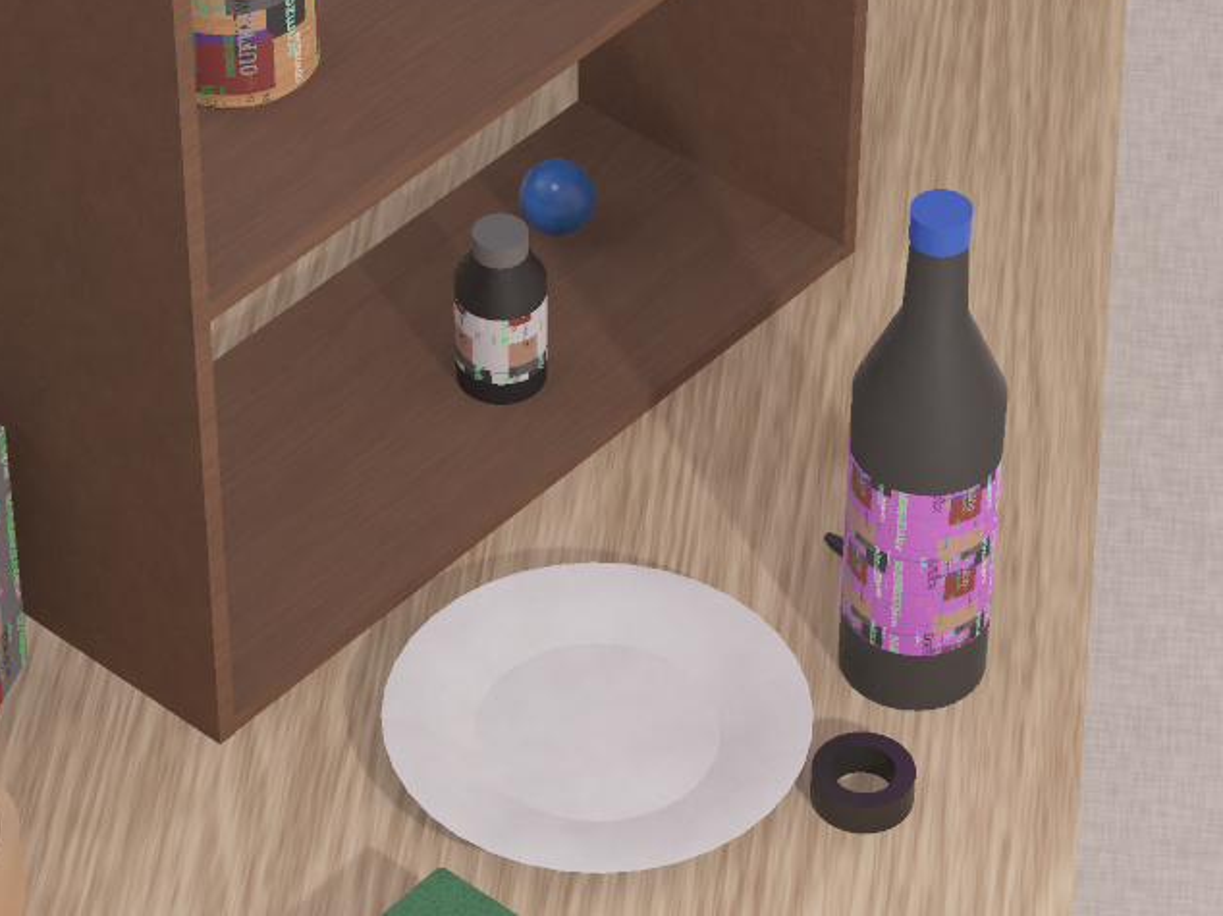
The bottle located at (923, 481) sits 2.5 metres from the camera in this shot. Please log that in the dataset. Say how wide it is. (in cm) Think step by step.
Depth ~ 250.0 cm (as stated)
Edge pixels: (848, 445), (1002, 454)
Size in pixels = sqrt((1002 - 848)**2 + (454 - 445)**2) = 154 px
Focal length ~ 5020 px
True size = depth * size in pixels / focal length = 250.0 * 154 / 5020 = 7.7 cm
